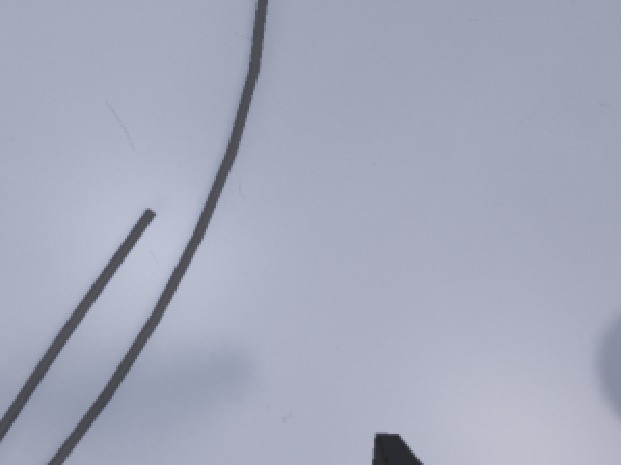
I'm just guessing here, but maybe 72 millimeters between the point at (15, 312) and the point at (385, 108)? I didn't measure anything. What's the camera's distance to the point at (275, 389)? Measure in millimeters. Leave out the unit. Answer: 200
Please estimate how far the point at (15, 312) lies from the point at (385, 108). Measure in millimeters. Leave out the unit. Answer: 123
